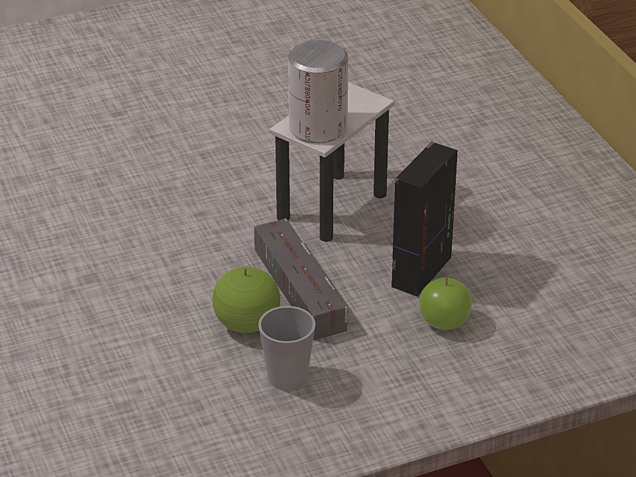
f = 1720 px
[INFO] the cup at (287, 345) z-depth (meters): 1.95
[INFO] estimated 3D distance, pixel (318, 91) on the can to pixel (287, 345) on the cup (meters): 0.34
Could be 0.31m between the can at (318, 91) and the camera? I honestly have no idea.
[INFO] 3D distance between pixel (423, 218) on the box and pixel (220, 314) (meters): 0.27
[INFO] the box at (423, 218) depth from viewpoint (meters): 2.08
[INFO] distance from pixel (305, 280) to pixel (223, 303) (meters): 0.12
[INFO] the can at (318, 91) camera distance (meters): 2.1
